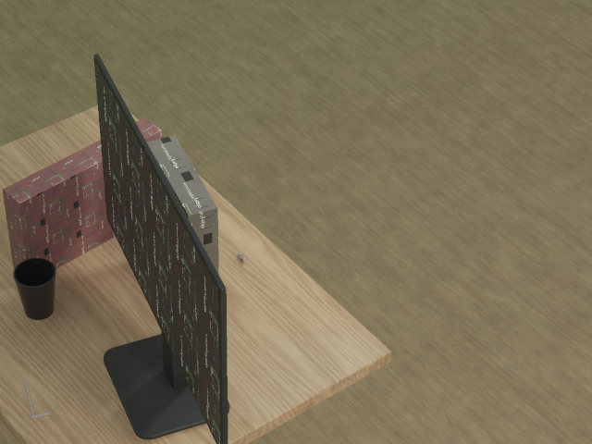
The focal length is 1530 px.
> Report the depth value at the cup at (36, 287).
The cup at (36, 287) sits about 2.69m away.
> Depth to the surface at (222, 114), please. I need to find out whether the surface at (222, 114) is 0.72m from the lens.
4.55m, roughly.
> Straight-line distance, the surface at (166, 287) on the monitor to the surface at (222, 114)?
Somewhere around 2.16m.
